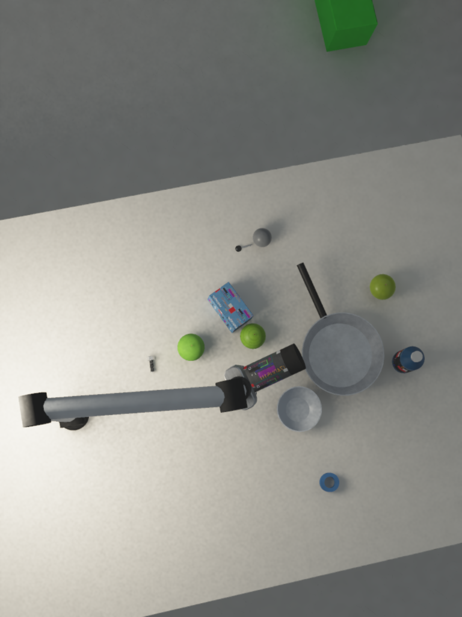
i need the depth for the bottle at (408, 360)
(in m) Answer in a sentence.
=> I'd estimate 2.93 m.
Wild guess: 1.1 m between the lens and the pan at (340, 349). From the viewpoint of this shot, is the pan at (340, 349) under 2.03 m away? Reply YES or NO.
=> NO
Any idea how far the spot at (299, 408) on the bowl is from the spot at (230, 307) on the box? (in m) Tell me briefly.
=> Around 0.36 m, point to point.
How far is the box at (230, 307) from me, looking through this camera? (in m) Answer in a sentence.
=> It's 2.96 m away.
